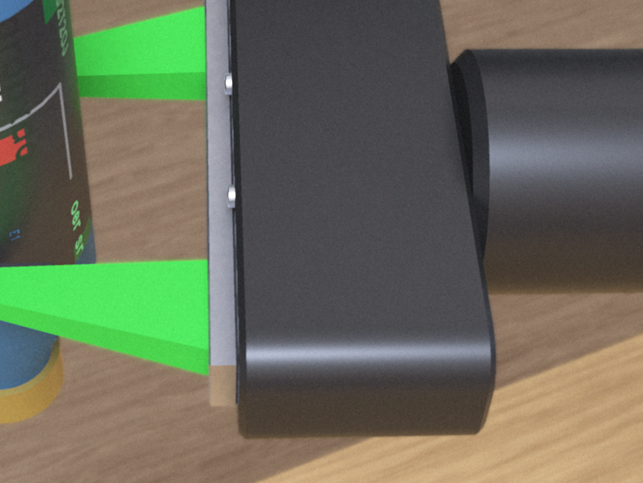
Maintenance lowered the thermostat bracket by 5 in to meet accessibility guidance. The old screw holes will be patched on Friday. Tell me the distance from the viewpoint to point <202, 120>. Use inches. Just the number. 75
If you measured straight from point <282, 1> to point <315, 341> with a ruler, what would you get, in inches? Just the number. 4
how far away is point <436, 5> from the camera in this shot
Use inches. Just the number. 14
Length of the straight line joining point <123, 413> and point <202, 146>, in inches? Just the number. 17
